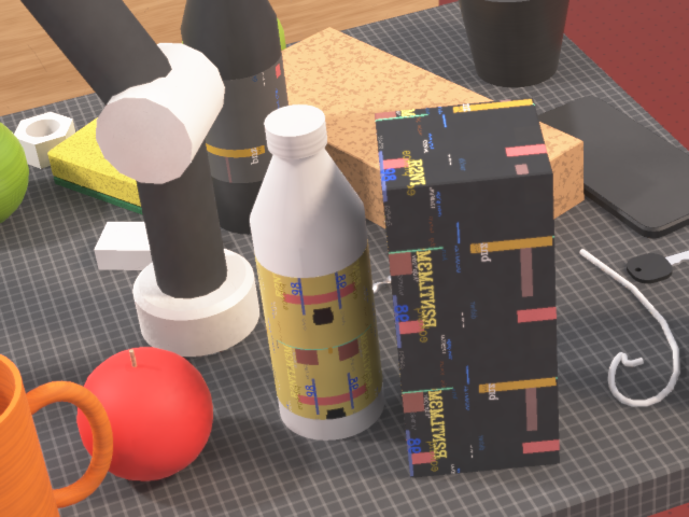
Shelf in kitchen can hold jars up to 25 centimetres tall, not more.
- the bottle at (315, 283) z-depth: 81 centimetres
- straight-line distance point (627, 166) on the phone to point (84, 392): 43 centimetres
